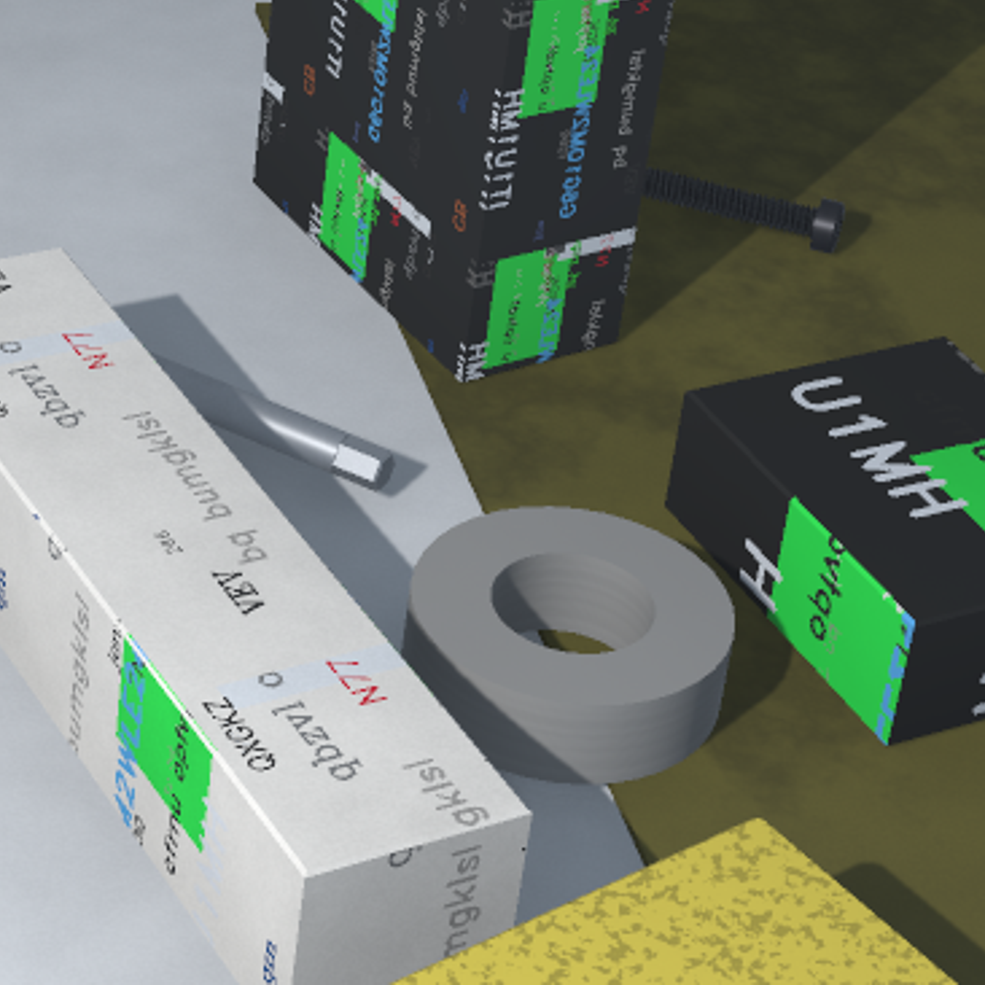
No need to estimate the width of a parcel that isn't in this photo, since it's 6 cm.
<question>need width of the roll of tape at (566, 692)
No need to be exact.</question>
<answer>Approx. 6 cm.</answer>
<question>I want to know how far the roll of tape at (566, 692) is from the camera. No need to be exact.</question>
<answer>Approx. 69 cm.</answer>
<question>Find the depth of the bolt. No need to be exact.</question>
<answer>Approx. 88 cm.</answer>
